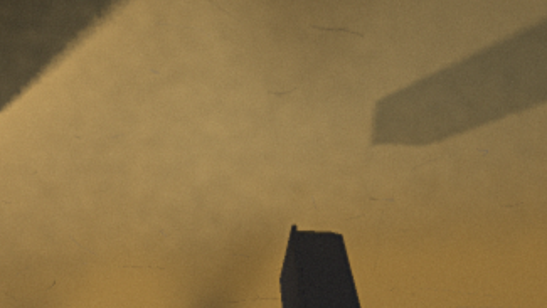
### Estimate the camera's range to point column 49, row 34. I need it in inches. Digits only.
4.3

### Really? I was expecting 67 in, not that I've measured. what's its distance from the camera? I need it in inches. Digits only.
4.3

